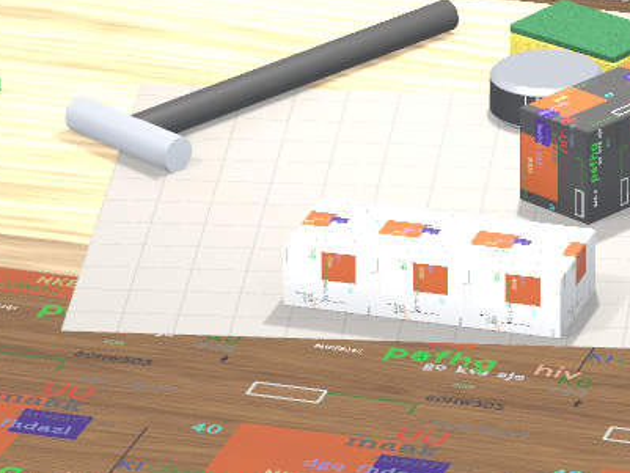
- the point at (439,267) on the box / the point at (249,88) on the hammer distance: 1.3 ft
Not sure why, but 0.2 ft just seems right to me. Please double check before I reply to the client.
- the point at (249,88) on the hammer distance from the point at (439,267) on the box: 1.3 ft
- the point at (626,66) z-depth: 17.7 ft
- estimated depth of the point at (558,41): 18.2 ft
